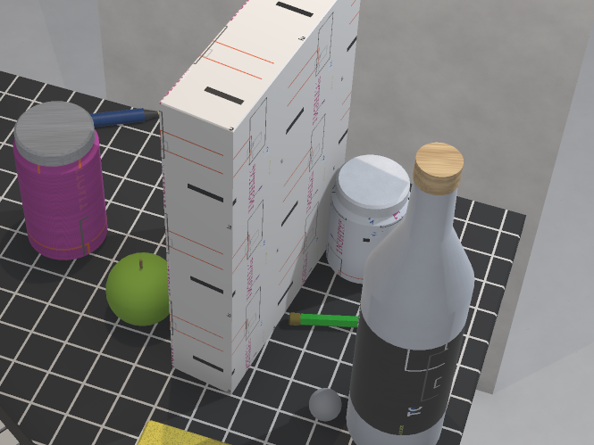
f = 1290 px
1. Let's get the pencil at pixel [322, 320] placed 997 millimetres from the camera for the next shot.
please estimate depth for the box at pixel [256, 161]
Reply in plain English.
The depth of the box at pixel [256, 161] is 878 millimetres.
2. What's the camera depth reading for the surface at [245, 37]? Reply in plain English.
Seen from the camera, the surface at [245, 37] lies at a depth of 873 millimetres.
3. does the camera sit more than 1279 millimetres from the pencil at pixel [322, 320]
no
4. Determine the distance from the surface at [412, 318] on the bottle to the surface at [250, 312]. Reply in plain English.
The Euclidean distance from the surface at [412, 318] on the bottle to the surface at [250, 312] measures 176 millimetres.
